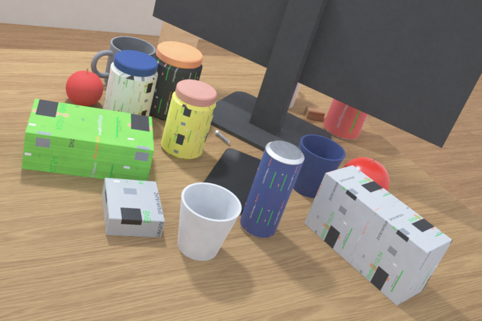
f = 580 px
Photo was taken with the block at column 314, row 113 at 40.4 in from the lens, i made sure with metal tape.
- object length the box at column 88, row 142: 6 in
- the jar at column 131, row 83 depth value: 32 in
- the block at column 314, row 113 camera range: 40.4 in
